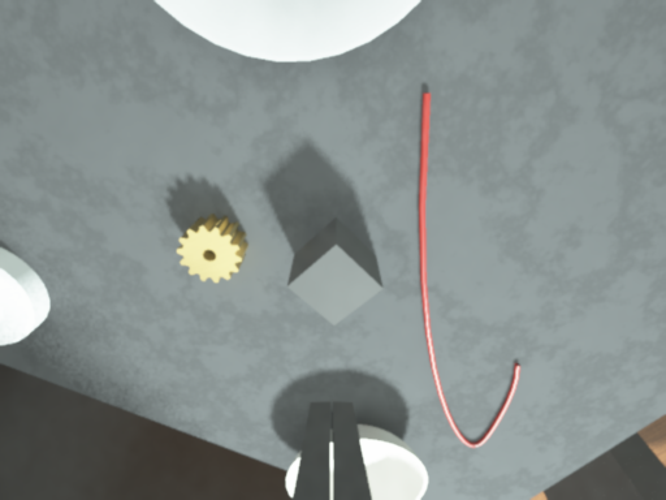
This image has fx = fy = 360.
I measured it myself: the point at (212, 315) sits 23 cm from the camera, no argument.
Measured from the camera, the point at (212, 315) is 23 cm away.
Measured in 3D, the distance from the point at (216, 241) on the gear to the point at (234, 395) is 14 cm.
